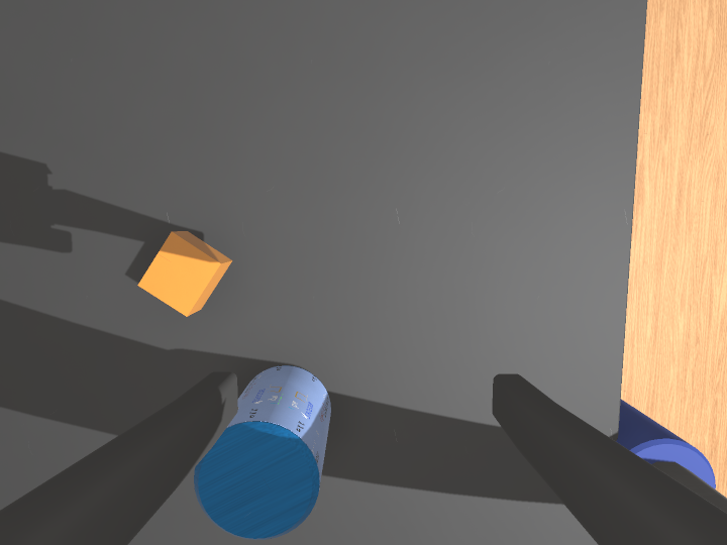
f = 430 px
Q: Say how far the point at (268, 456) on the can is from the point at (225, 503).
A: about 3.8 cm
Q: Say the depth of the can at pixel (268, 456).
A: about 24.7 cm
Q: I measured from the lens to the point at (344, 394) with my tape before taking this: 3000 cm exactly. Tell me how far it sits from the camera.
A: About 35.8 cm, going by the photo. Is 3000 cm a typo?
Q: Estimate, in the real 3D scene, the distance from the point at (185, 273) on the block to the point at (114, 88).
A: about 15.5 cm
